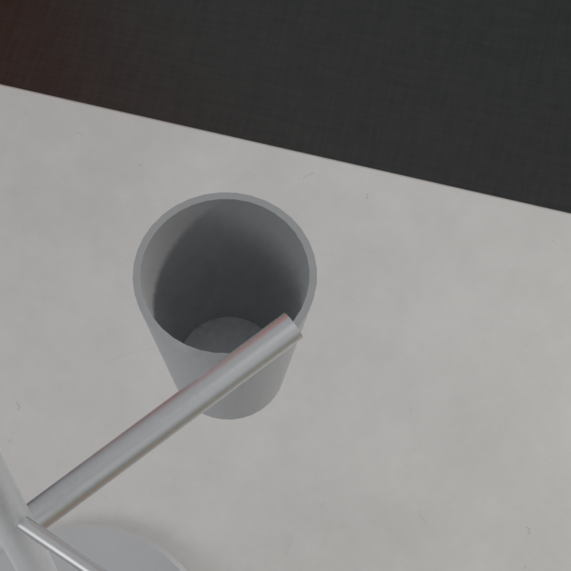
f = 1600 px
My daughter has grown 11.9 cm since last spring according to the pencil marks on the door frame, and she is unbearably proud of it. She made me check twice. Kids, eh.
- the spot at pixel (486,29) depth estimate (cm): 174.8
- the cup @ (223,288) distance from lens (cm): 70.9
